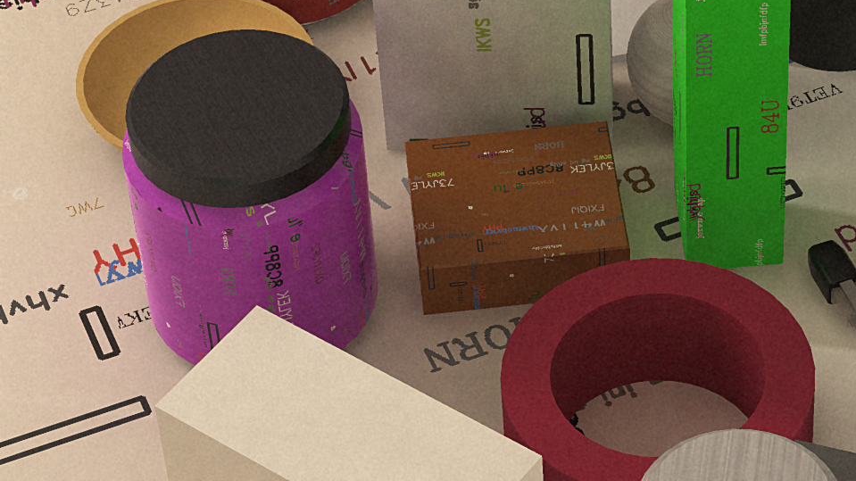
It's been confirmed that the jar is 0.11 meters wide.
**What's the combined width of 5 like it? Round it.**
0.55 meters

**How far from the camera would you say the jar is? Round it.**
About 1.46 meters

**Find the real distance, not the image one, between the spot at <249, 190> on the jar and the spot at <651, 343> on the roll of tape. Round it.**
About 0.21 meters

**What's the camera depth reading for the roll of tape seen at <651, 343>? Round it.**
About 1.53 meters

